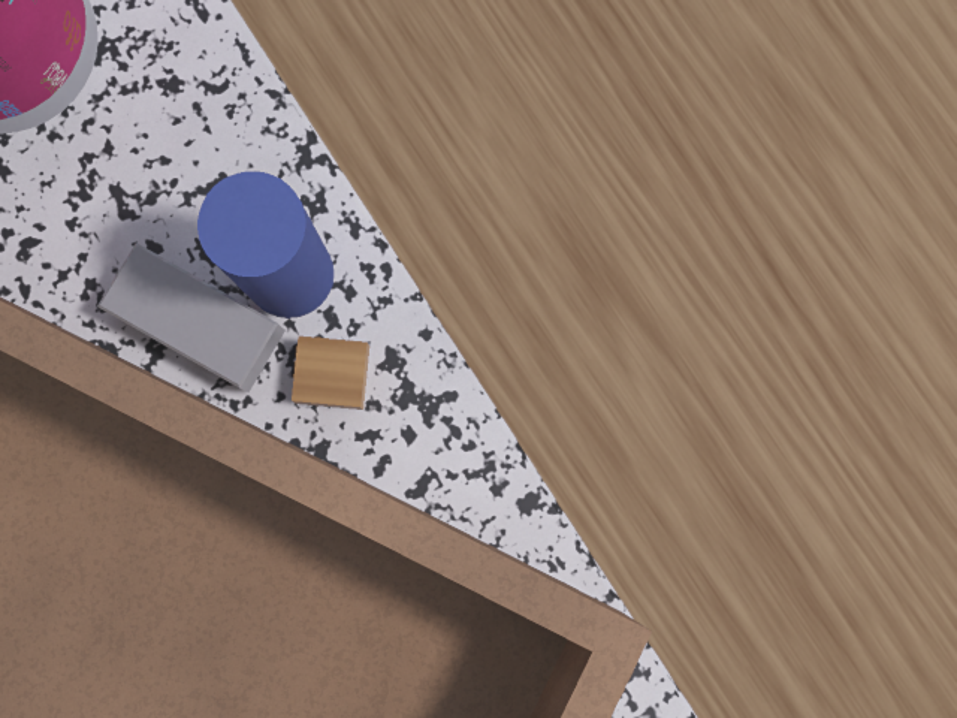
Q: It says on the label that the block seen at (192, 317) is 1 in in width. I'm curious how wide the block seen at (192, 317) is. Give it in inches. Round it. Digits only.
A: 1
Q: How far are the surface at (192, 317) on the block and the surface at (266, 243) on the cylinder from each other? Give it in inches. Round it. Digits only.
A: 3
